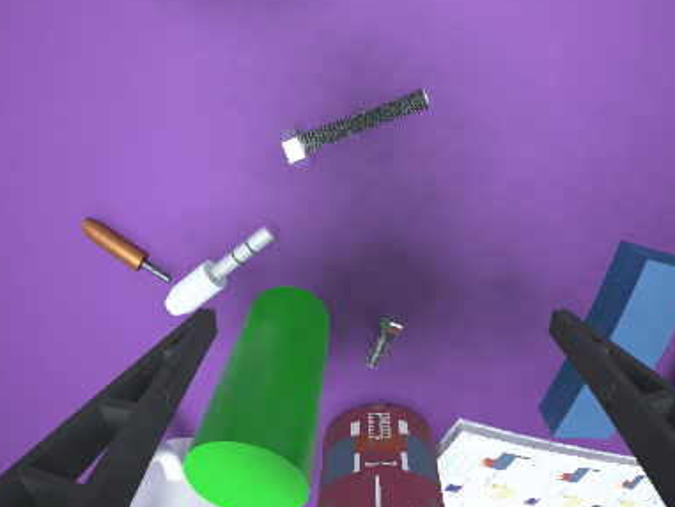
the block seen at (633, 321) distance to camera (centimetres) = 16
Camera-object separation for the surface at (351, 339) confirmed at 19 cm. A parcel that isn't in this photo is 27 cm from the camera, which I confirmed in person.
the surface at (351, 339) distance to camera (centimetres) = 19
